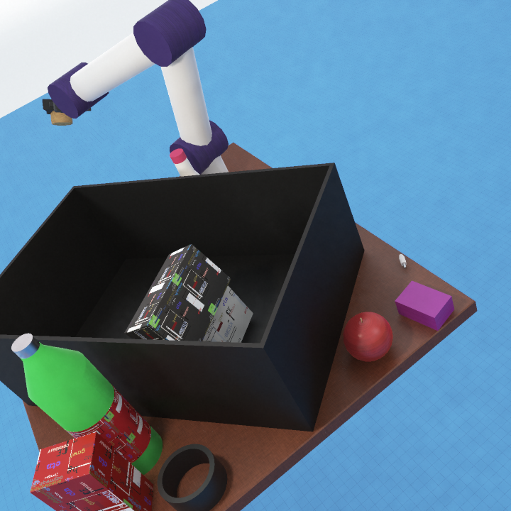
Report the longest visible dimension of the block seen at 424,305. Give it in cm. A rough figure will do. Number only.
9
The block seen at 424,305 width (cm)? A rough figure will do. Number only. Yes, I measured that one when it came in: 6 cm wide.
6
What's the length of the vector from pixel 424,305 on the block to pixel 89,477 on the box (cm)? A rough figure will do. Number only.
55
